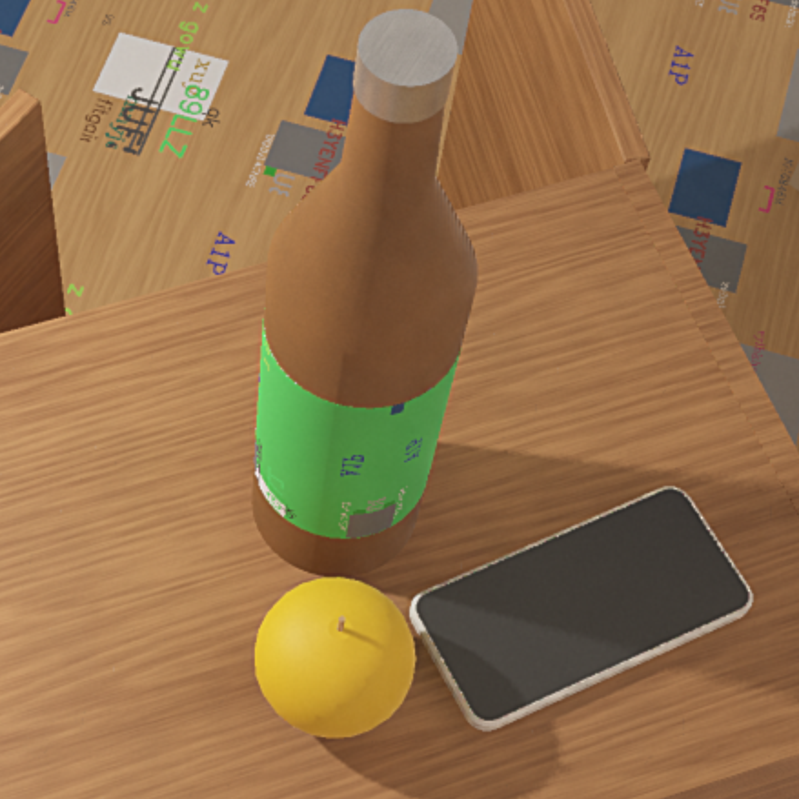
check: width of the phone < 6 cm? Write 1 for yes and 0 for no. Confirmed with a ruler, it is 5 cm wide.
1
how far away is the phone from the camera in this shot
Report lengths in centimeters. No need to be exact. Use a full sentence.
Relative to the camera, the phone sits at a depth of 56 cm.
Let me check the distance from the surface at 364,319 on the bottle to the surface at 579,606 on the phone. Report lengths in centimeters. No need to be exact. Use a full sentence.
The vector from the surface at 364,319 on the bottle to the surface at 579,606 on the phone has a length of 16 cm.
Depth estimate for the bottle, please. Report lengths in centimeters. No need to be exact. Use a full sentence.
The bottle has a depth from the camera of 45 cm.
